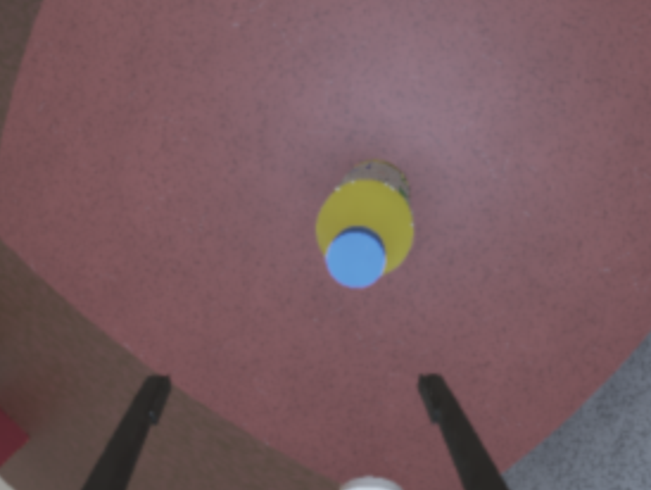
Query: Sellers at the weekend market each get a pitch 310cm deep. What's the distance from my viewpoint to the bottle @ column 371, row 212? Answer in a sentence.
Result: It's roughly 23.2cm from the lens.
